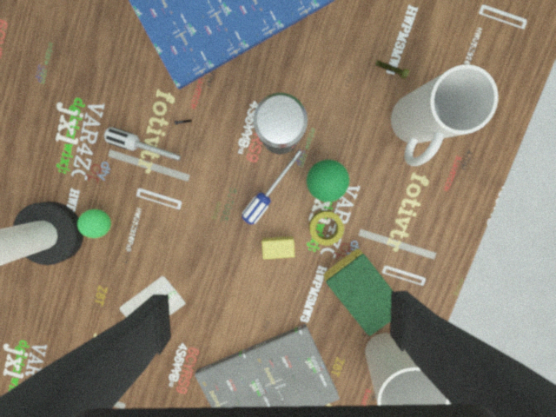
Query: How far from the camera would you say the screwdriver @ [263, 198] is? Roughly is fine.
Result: 42 cm.
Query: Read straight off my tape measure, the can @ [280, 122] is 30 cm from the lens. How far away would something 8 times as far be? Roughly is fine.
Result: 240 cm.
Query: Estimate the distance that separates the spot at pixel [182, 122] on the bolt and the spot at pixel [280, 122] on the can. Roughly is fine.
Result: 19 cm.
